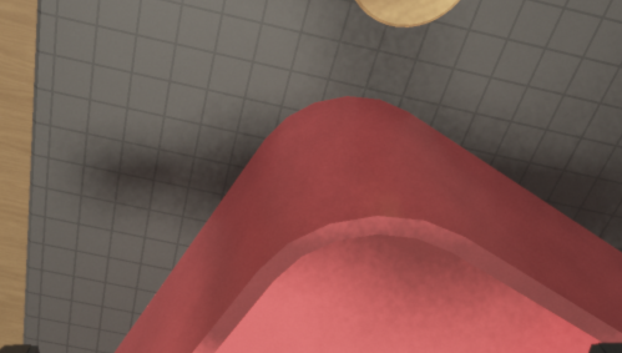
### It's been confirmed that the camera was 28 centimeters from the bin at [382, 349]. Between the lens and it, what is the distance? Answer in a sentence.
The depth of the bin at [382, 349] is 28 centimeters.

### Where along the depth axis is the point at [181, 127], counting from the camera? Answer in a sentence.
The point at [181, 127] is at a depth of 23 centimeters.

